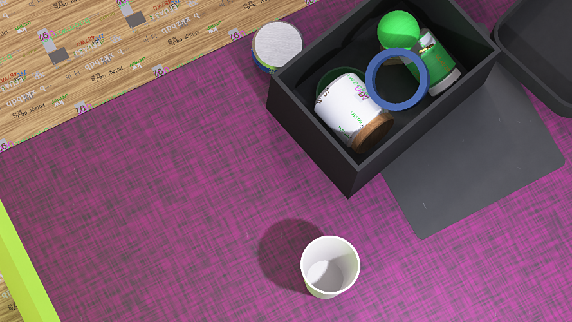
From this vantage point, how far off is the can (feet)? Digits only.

10

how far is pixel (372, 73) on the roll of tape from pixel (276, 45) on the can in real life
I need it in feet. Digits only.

0.6

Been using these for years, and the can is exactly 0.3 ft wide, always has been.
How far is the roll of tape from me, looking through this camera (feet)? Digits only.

10.3

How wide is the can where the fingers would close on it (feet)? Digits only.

0.3

